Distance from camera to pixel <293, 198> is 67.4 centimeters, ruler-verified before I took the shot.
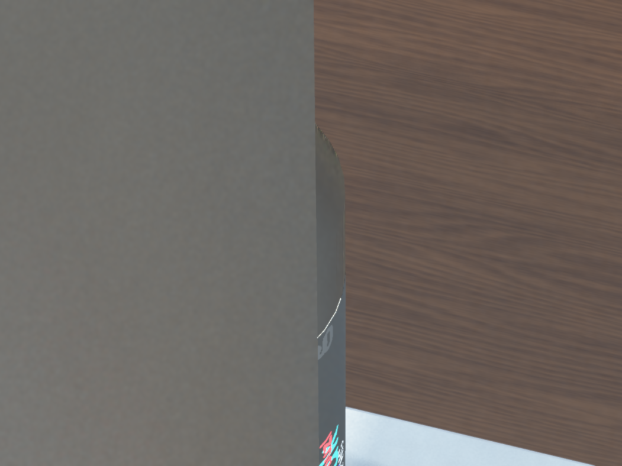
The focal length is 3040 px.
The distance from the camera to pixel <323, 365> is 84.6 centimeters.
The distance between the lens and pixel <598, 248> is 183.5 centimeters.
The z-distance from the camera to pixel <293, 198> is 67.4 centimeters.
